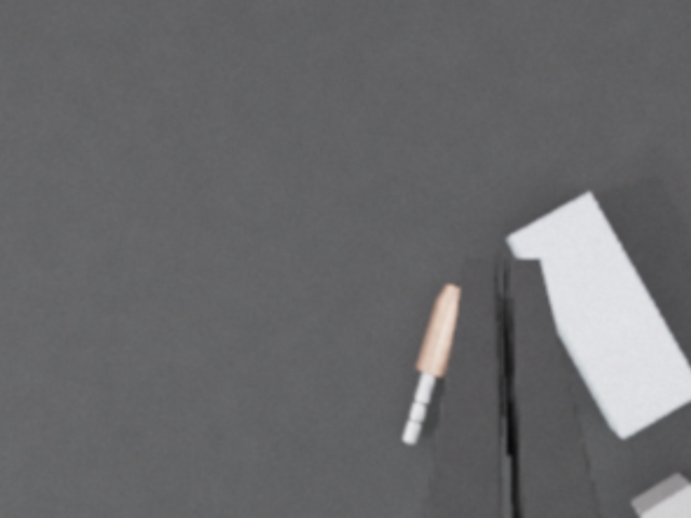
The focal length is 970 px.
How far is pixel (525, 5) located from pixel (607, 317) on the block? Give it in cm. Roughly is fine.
About 14 cm

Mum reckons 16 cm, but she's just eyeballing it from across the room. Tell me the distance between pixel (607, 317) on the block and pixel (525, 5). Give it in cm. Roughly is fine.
About 14 cm

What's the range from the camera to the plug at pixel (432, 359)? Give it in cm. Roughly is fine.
About 40 cm

